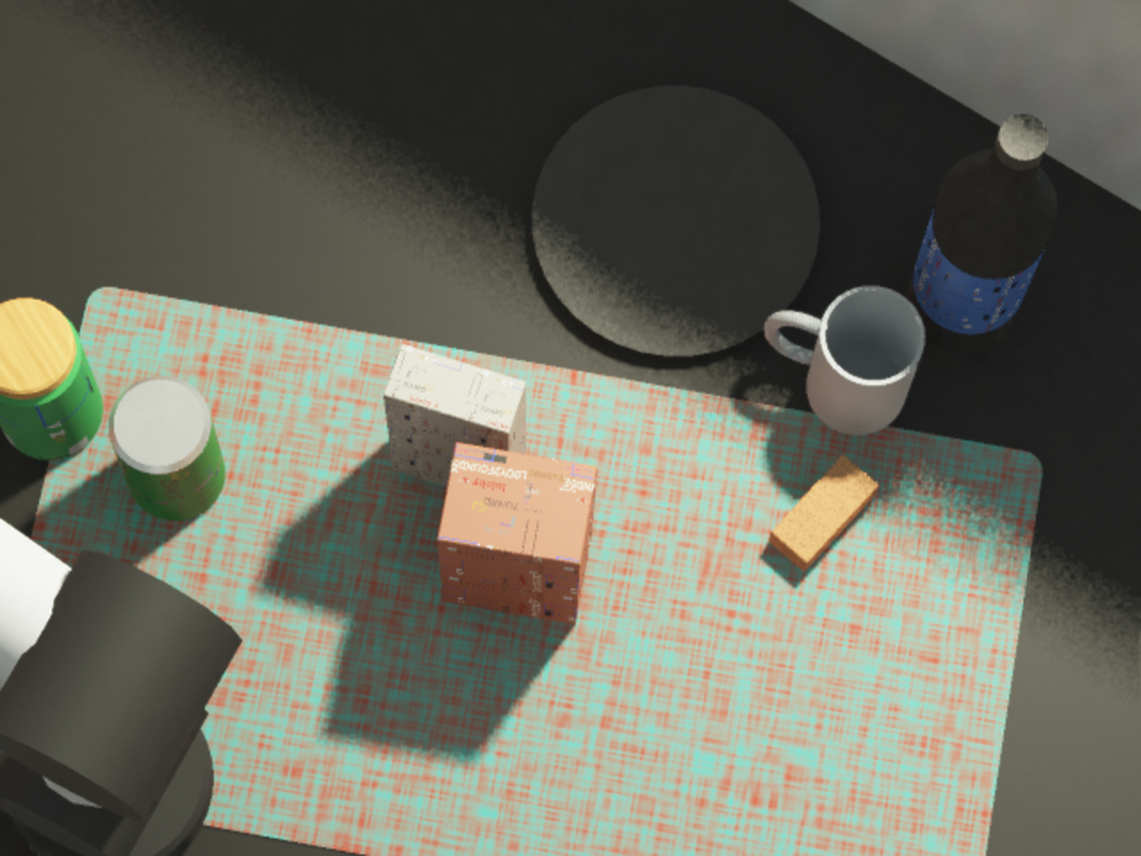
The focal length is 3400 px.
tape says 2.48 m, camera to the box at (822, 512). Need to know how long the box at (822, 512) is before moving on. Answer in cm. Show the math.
Depth ~ 248.0 cm (as stated)
Edge pixels: (785, 554), (861, 471)
Apparent size = sqrt((861 - 785)**2 + (554 - 471)**2) = 113 px
Physical size = depth * apparent size / focal length = 248.0 * 113 / 3400 = 8.2 cm
